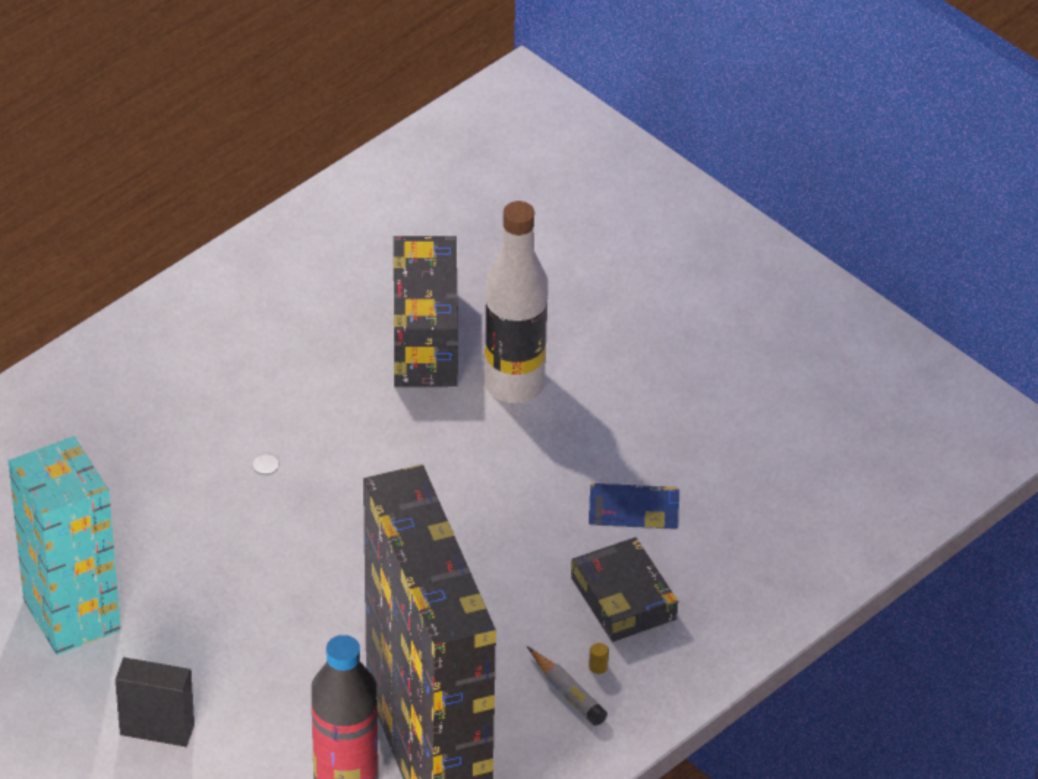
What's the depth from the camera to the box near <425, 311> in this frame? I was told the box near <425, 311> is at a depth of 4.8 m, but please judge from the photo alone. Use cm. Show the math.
Physical size: about 6.1 cm
Edges: (394, 311), (457, 311)
Size in the image = 457 - 394 = 63 px
Focal length: about 4060 px
Distance = focal length * physical size / size in the image = 4060 * 6.1 / 63 = 393.1 cm
